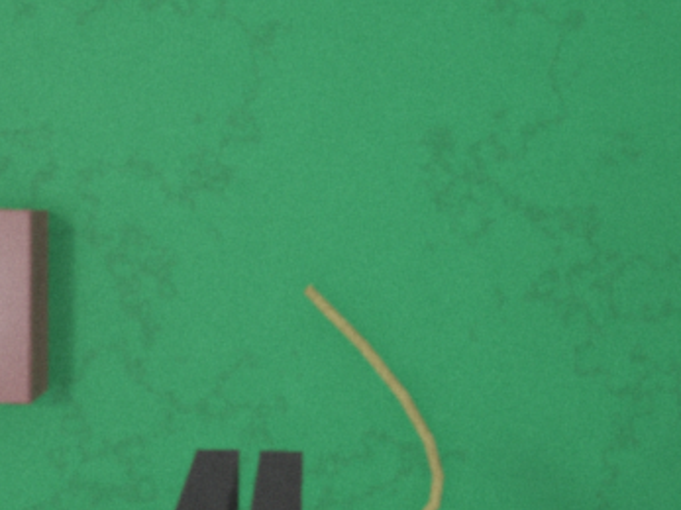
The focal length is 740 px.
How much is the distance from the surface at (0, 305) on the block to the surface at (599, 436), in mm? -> 281
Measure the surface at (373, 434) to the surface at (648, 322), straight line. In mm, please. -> 142
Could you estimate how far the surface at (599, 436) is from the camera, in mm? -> 361
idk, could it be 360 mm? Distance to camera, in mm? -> 361
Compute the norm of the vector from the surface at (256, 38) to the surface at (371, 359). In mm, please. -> 157
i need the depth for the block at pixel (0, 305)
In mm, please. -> 305
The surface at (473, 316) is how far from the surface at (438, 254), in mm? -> 34
